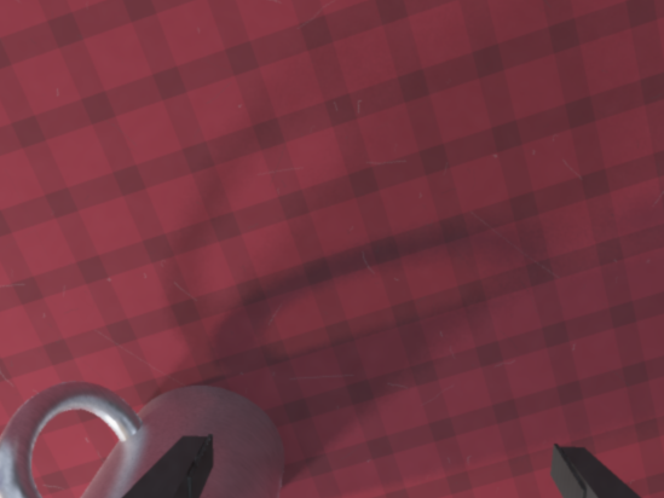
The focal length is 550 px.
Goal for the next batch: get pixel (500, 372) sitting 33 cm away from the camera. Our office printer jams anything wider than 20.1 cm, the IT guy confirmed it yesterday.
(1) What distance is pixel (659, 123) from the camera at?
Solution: 20.7 cm
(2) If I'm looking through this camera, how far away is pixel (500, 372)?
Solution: 23.6 cm
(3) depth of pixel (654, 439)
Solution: 24.3 cm
